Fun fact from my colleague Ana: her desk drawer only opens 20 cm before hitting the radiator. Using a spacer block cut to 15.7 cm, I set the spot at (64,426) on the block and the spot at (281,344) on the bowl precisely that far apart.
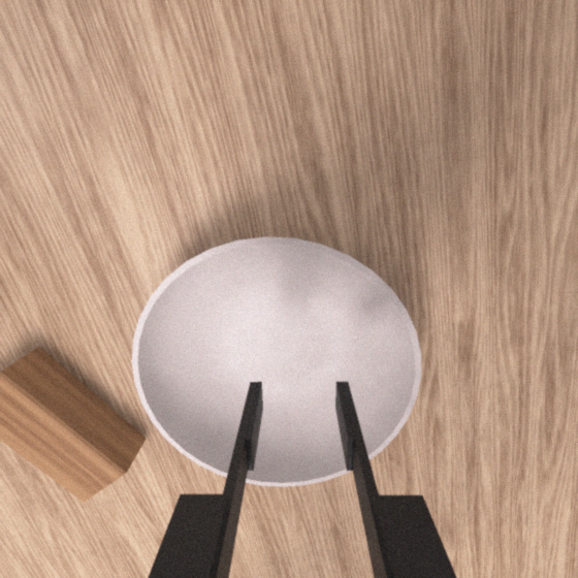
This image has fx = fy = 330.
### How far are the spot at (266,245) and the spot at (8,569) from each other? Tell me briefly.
It comes to 43.6 cm.

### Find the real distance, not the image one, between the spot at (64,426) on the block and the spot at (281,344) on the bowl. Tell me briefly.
You said it's 15.7 cm.

